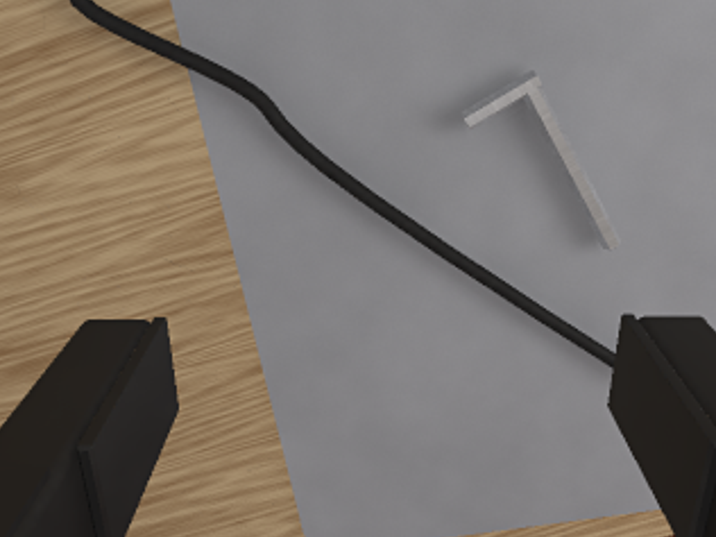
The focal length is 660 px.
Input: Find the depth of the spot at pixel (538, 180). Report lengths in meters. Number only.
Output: 0.249
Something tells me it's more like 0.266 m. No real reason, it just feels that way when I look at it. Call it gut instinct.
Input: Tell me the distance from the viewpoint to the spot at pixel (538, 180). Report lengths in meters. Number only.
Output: 0.249
